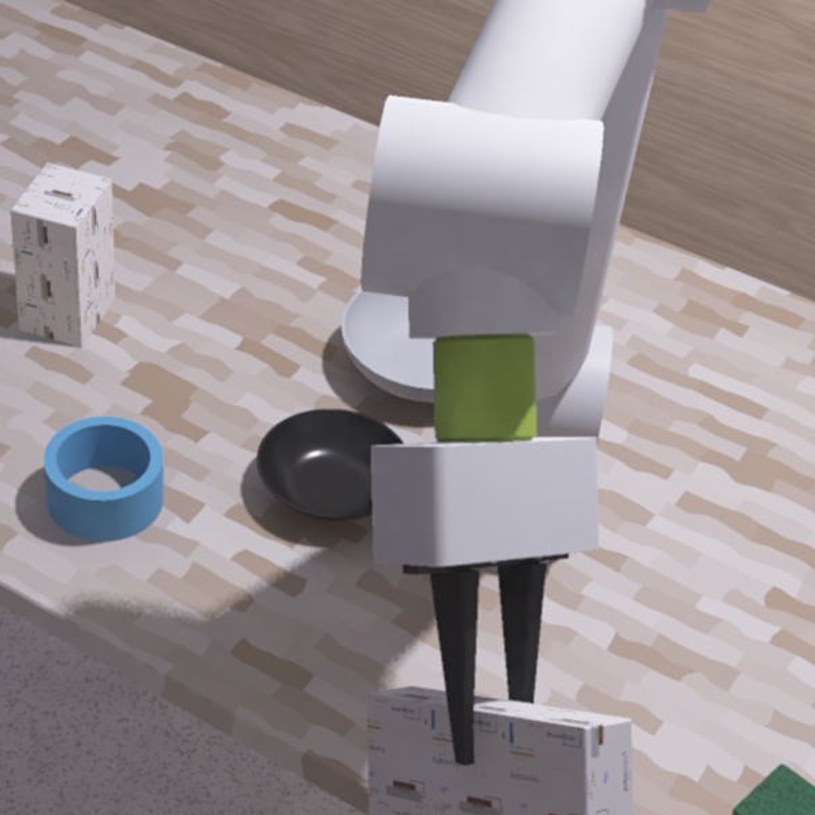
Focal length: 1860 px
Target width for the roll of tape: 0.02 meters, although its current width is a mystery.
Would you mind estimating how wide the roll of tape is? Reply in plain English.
0.09 meters wide.
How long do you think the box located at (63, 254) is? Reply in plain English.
It comes to about 0.15 meters.
